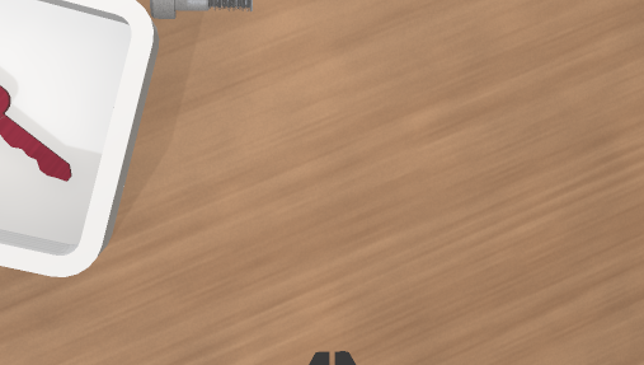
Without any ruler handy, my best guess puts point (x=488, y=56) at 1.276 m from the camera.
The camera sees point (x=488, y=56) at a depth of 0.293 m.
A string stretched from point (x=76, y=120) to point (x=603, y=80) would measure 0.192 m.
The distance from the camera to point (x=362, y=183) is 0.291 m.
